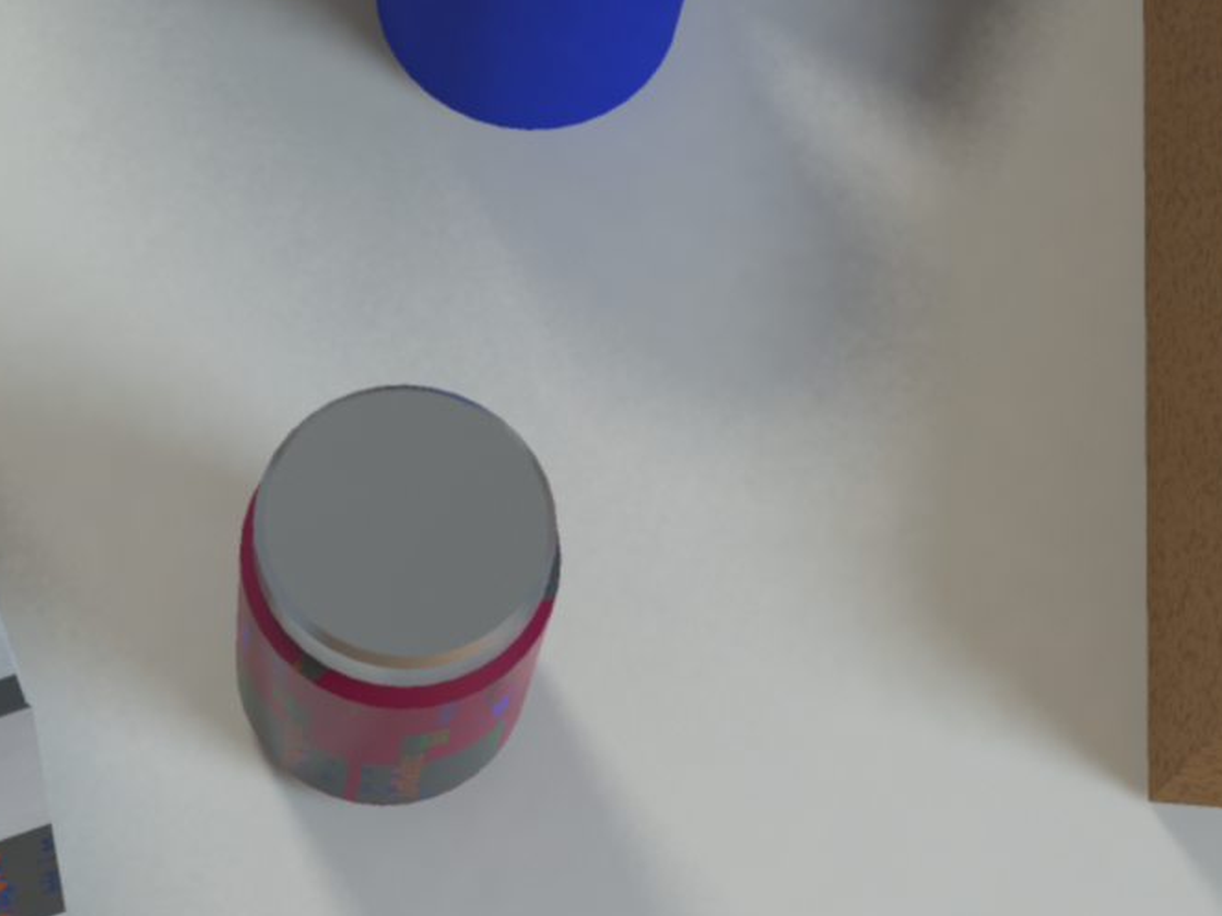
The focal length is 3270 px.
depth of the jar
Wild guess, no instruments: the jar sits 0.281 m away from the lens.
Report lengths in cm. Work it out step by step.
True span ≈ 6.4 cm
Edge pixels: (239, 585), (554, 605)
Apparent span = √((554 − 239)² + (605 − 585)²) = 316 px
Distance = focal length × true span / apparent span = 3270 × 6.4 / 316 = 66.2 cm
